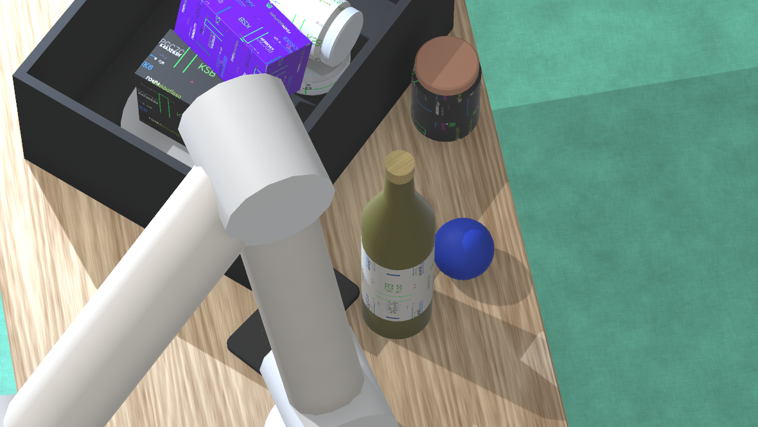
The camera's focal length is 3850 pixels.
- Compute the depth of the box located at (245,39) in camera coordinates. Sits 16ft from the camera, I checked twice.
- 16ft
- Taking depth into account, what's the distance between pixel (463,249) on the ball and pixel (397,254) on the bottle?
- around 0.6ft
